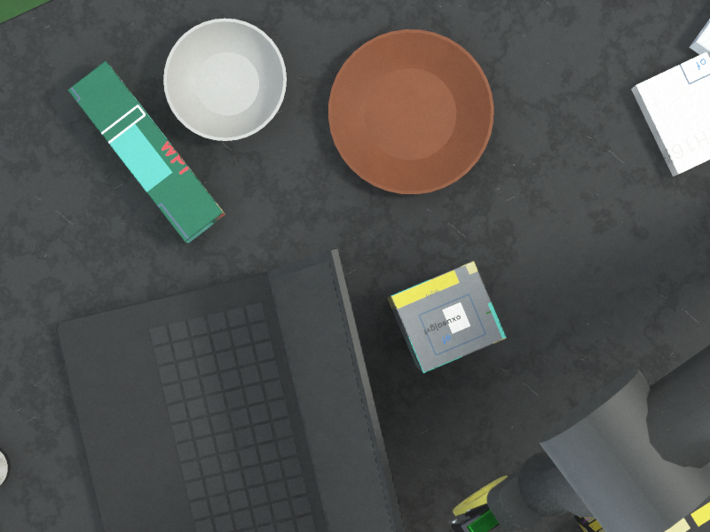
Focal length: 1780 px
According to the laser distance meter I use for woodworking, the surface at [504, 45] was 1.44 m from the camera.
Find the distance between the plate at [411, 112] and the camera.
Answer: The camera sees the plate at [411, 112] at a depth of 1.44 m.
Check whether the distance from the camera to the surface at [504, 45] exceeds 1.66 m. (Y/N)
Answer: N
